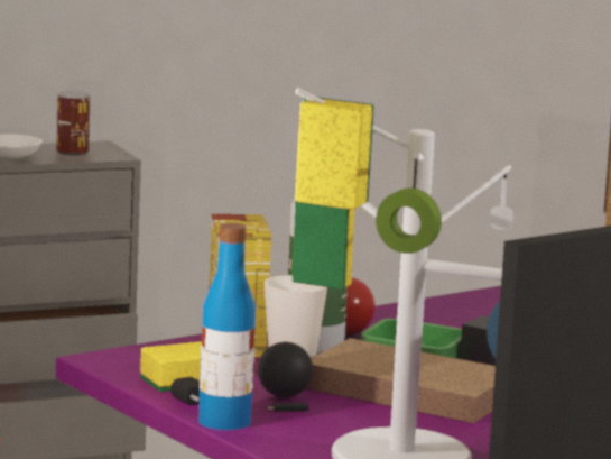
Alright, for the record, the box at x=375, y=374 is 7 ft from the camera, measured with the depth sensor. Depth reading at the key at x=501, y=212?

6.6 ft

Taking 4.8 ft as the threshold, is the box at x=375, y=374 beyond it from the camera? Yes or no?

yes

